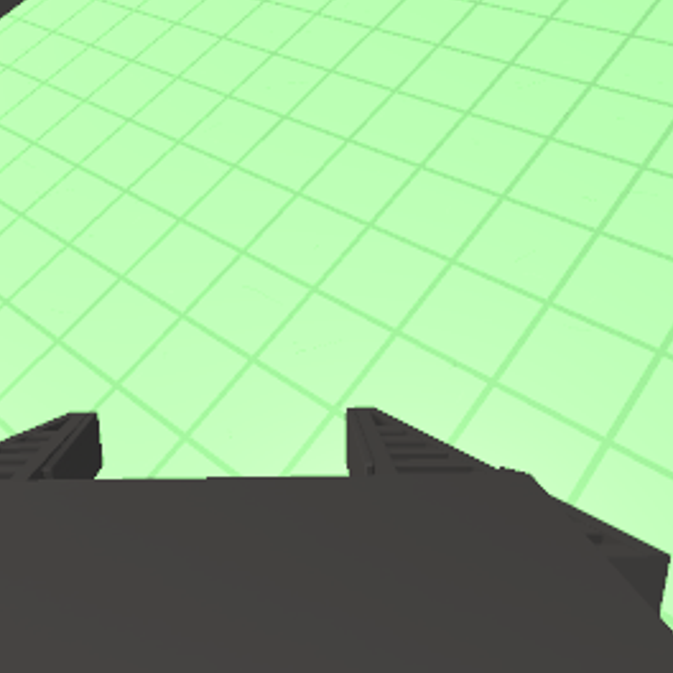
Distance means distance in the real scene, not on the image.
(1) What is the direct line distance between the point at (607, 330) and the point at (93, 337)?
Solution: 8.5in
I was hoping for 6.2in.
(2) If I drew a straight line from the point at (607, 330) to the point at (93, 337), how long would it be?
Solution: 8.5in
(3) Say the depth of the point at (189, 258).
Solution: 11.1in
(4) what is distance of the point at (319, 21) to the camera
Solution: 14.9in
